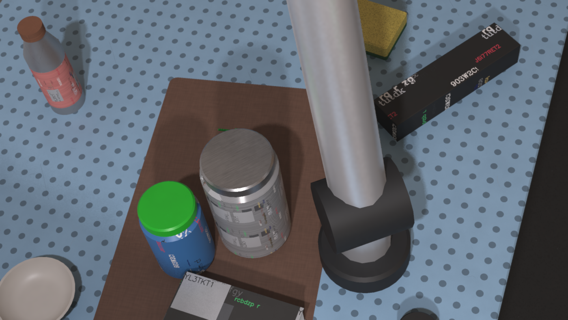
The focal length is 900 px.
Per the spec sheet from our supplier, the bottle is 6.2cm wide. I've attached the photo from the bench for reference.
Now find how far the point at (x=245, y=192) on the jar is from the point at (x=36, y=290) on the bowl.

approximately 39.6cm

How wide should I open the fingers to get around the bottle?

6.2cm

